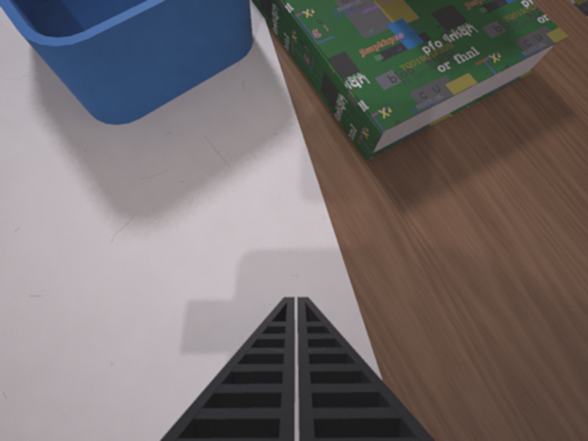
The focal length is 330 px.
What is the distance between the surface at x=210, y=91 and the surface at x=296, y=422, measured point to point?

0.178 m

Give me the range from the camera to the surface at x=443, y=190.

0.184 m

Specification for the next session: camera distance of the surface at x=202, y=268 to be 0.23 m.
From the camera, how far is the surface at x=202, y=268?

0.162 m

